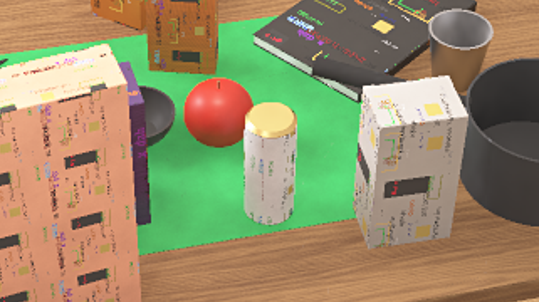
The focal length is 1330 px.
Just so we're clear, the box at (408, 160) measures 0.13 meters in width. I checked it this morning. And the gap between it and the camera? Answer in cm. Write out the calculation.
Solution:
Real span = 13.0 cm (as stated)
Opposite edges: (358, 157), (458, 166)
Span in the image = √((458 − 358)² + (166 − 157)²) = 100 px
Depth = focal length × real span / span in the image = 1330 × 13.0 / 100 = 172.9 cm
